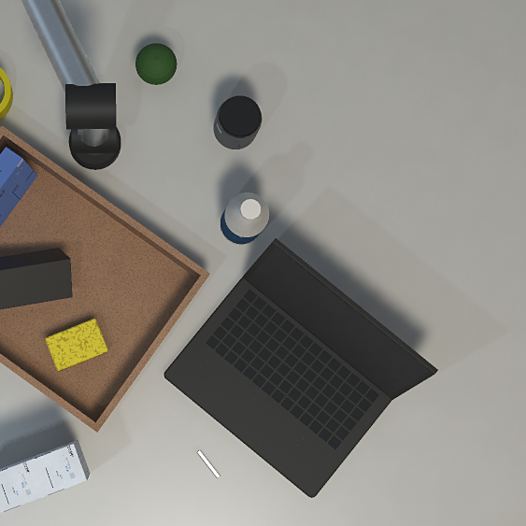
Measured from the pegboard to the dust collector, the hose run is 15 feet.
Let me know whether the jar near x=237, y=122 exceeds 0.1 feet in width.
Yes.
